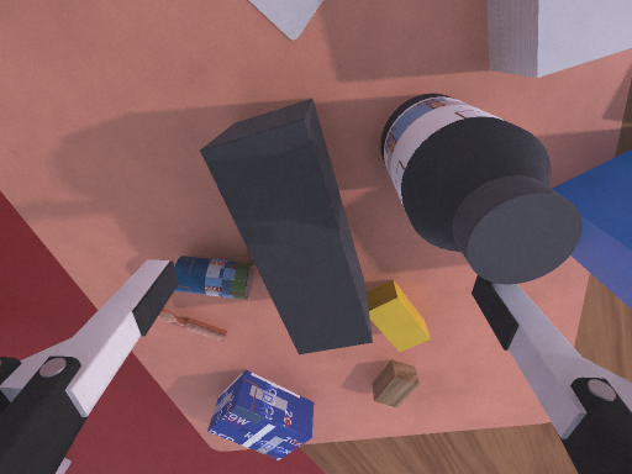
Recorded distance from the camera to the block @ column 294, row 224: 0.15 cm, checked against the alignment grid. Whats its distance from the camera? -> I think there's been a mix-up: it looks like 0.151 m, not 0.15 cm.
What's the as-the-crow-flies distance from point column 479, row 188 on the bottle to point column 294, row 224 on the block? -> 0.082 m
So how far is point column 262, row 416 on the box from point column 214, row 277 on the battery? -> 0.145 m
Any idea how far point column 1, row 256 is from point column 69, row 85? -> 1.569 m
